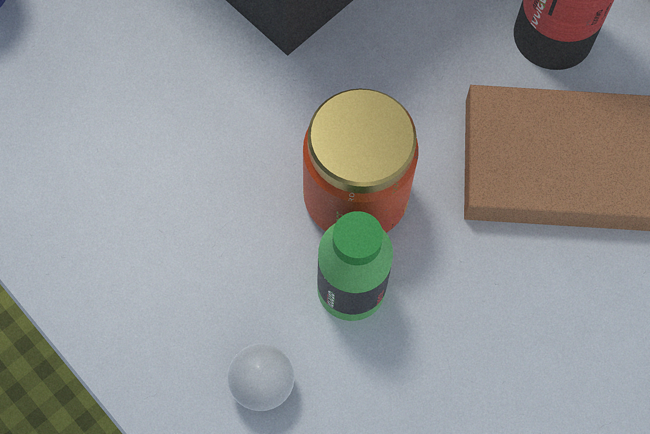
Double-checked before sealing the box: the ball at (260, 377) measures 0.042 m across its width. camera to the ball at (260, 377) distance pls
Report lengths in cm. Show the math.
Real size = 4.2 cm, as given
Endpoints: (227, 377), (294, 377)
Size in the image = 294 - 227 = 67 px
Focal length ~ 1100 px
Distance = focal length * real size / size in the image = 1100 * 4.2 / 67 = 69.0 cm
